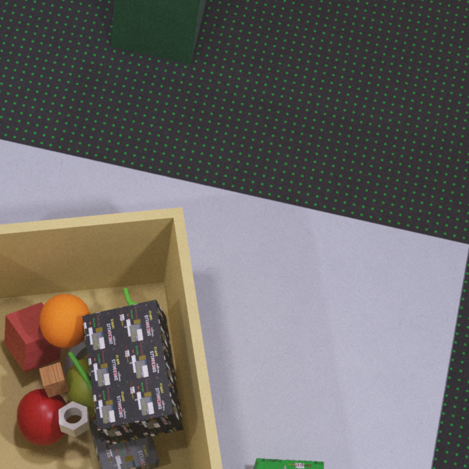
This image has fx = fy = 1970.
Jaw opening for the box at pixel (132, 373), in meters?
around 0.11 m
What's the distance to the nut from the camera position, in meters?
around 2.66 m
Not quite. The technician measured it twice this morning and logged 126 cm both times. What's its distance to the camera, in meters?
1.26 m
